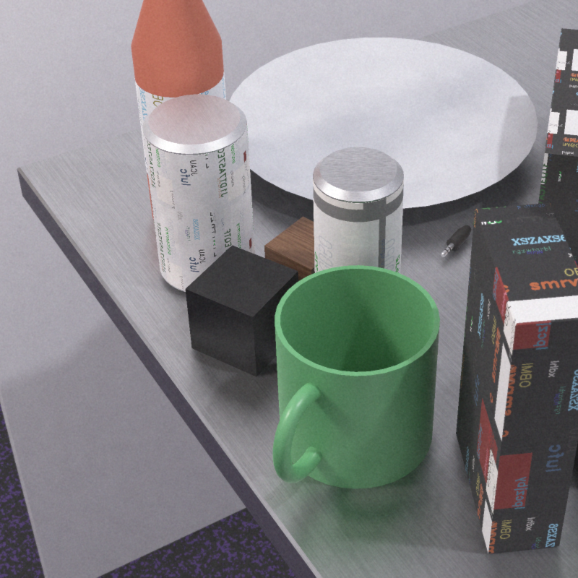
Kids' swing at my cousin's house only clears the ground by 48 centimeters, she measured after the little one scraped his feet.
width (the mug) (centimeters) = 9
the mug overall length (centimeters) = 13
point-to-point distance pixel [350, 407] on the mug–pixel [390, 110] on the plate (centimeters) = 40
